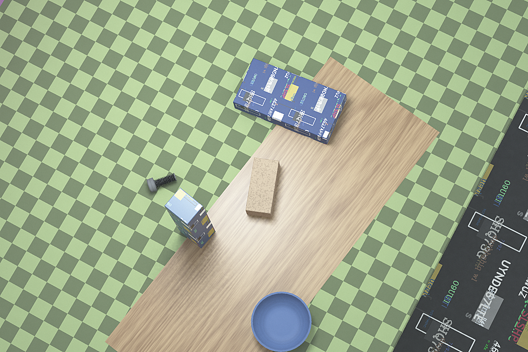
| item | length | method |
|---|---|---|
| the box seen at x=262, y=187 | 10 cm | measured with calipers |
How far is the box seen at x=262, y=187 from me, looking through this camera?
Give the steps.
Physical size ≈ 10.0 cm (your figure)
Edge pixels: (258, 215), (267, 159)
Size in the image = √((267 - 258)² + (215 - 159)²) = 57 px
Focal length ≈ 1240 px
Distance from the camera = focal length × physical size / size in the image = 1240 × 10.0 / 57 = 217.5 cm
